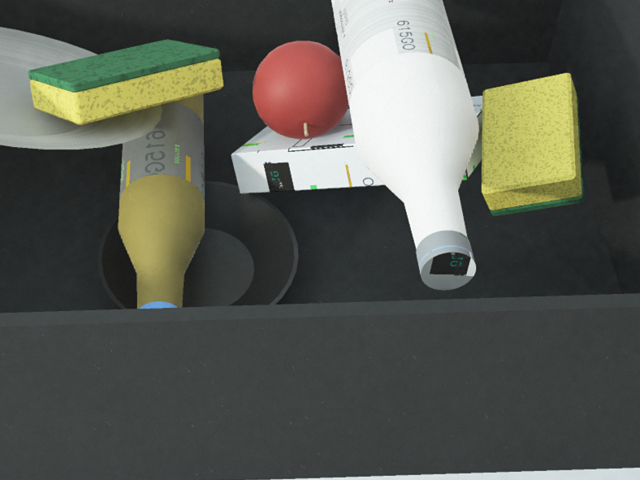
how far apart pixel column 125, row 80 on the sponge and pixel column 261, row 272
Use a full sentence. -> Measured point to point, pixel column 125, row 80 on the sponge and pixel column 261, row 272 are 17.4cm apart.
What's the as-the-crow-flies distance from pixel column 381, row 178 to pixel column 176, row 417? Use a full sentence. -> A straight line from pixel column 381, row 178 to pixel column 176, row 417 would be 18.8cm long.
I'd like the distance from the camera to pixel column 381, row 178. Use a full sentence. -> Relative to the camera, pixel column 381, row 178 sits at a depth of 68.4cm.
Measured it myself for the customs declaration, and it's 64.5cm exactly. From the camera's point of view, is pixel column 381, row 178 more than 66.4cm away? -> no
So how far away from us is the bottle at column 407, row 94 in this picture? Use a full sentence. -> The camera sees the bottle at column 407, row 94 at a depth of 63.2cm.
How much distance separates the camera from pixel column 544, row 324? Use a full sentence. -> Relative to the camera, pixel column 544, row 324 sits at a depth of 56.8cm.
